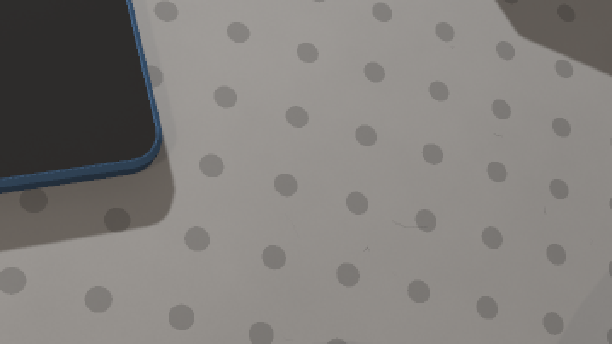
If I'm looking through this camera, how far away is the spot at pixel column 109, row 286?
roughly 25 centimeters
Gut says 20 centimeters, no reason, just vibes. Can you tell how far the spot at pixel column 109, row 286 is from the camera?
roughly 25 centimeters
